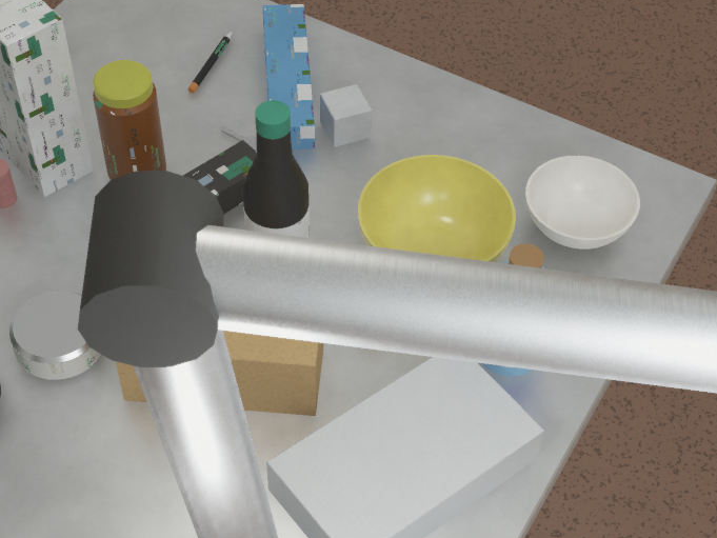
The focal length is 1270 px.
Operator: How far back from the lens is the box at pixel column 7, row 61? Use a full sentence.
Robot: In camera coordinates, the box at pixel column 7, row 61 has a depth of 118.9 centimeters.
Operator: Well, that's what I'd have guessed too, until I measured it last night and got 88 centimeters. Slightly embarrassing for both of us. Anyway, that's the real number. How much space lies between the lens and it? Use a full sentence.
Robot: The box at pixel column 7, row 61 sits 88 centimeters from the camera.
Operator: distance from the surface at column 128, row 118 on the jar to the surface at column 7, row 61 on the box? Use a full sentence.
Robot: From the surface at column 128, row 118 on the jar to the surface at column 7, row 61 on the box it is 9.4 centimeters.
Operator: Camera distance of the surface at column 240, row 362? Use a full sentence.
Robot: The distance between the lens and the surface at column 240, row 362 is 82 centimeters.
